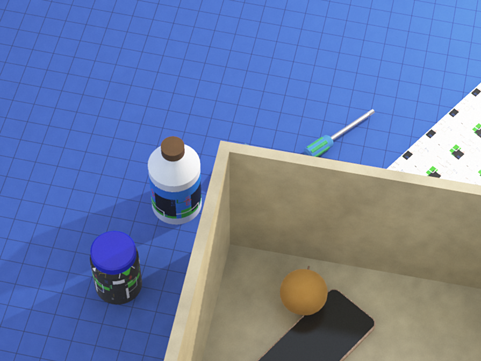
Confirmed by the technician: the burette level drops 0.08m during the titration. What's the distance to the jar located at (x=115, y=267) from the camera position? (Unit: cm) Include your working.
Real size ≈ 5.9 cm
Opposite edges: (92, 271), (139, 263)
Size in the image = √((139 − 92)² + (271 − 263)²) = 48 px
Focal length ≈ 1260 px
Depth = focal length × real size / size in the image = 1260 × 5.9 / 48 = 154.9 cm
